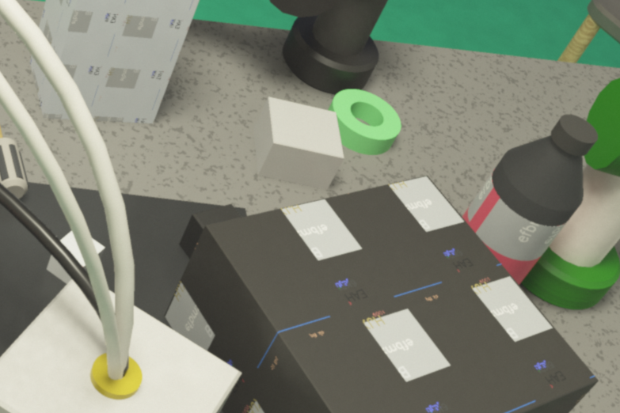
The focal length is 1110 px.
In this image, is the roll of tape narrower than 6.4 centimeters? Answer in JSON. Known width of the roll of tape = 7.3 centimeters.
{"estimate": false}
